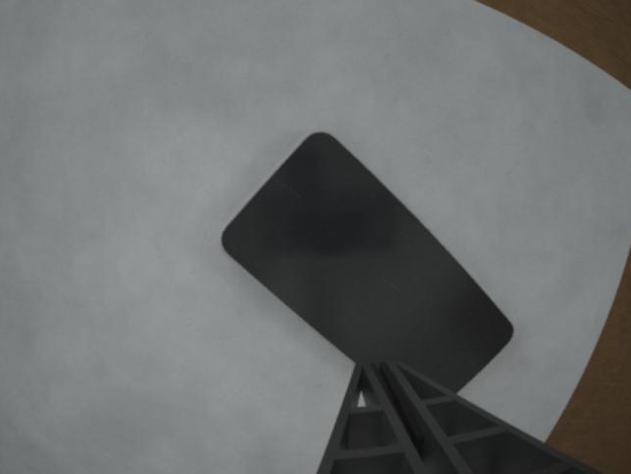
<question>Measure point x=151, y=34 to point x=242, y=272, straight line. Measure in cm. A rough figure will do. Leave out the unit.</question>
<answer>13</answer>
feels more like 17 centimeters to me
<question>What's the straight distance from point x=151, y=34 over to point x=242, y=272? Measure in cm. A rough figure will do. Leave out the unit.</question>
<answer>13</answer>
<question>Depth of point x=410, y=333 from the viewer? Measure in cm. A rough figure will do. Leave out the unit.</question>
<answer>17</answer>
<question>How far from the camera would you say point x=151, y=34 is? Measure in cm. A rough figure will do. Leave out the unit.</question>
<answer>15</answer>
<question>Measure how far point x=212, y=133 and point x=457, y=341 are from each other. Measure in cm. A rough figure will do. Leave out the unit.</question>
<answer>16</answer>
